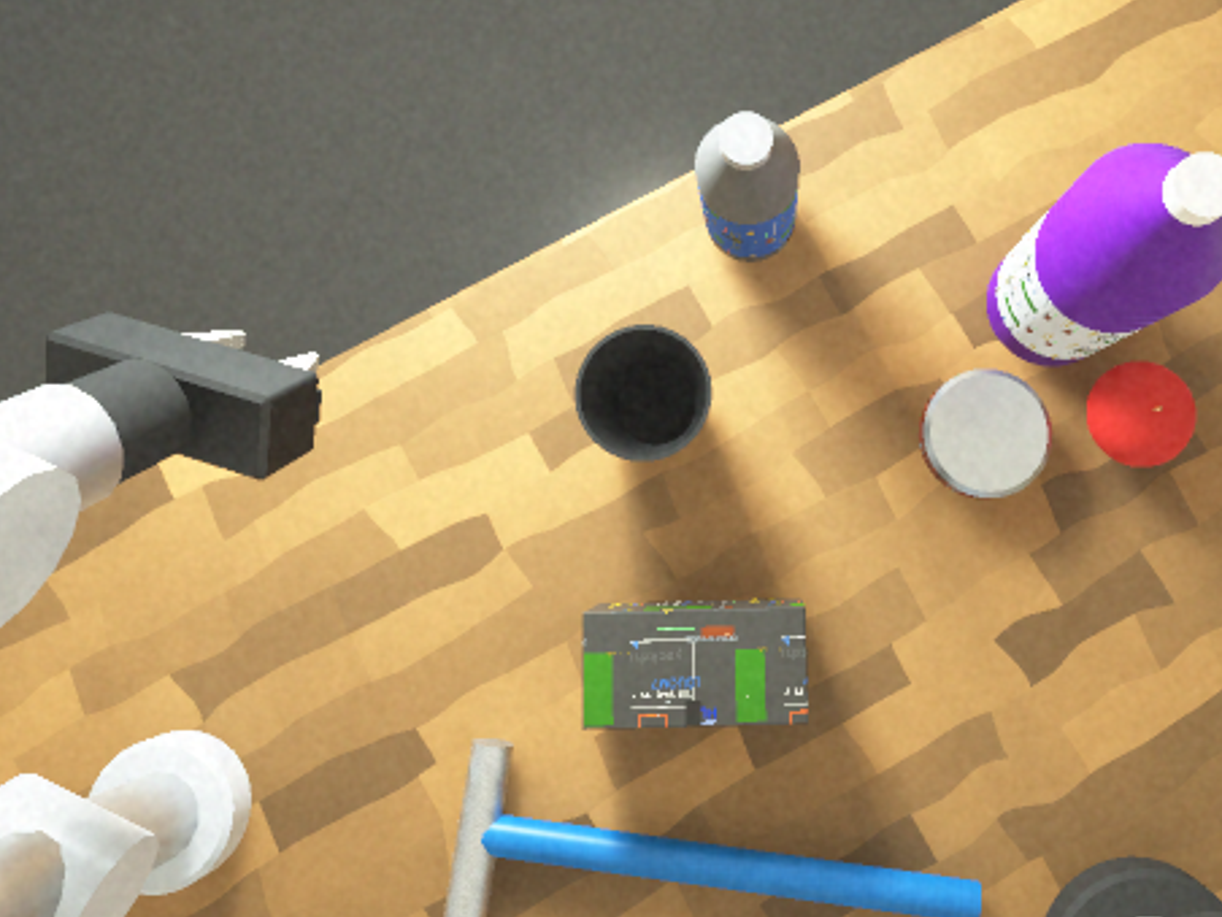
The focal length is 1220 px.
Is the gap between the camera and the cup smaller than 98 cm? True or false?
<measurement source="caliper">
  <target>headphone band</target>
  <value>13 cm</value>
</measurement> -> True.
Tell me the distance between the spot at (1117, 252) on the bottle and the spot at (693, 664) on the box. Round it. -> 35 cm.
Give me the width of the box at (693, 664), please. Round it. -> 7 cm.
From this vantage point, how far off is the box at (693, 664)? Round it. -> 73 cm.
